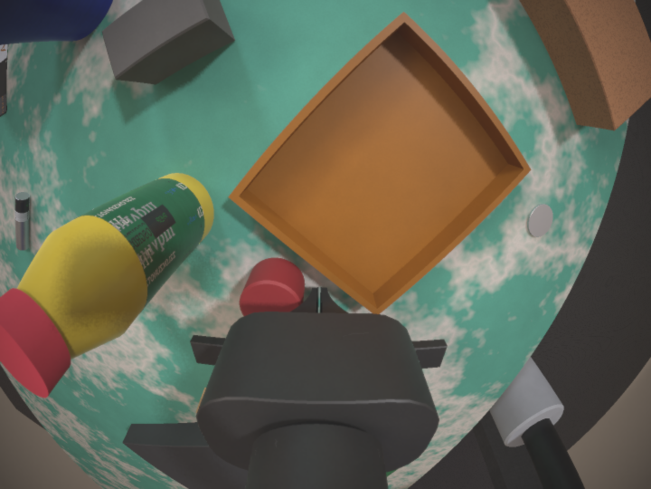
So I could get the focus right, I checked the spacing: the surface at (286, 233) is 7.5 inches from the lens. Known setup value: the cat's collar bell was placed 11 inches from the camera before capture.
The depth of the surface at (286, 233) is 7.5 inches.
